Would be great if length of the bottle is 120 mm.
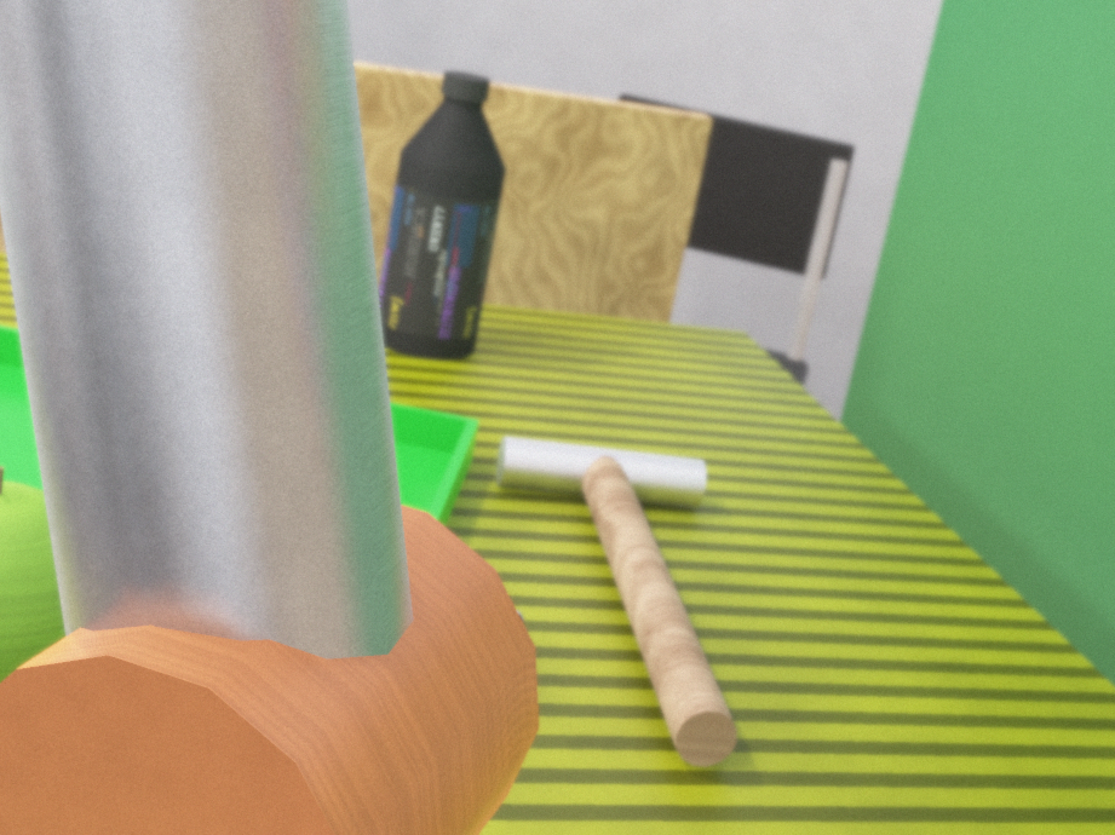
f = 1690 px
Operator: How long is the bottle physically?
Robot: Approx. 182 mm.
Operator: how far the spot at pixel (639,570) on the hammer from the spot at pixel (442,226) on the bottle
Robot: Approx. 355 mm.
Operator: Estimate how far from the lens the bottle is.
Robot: Approx. 1058 mm.
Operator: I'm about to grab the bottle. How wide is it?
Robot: Approx. 67 mm.
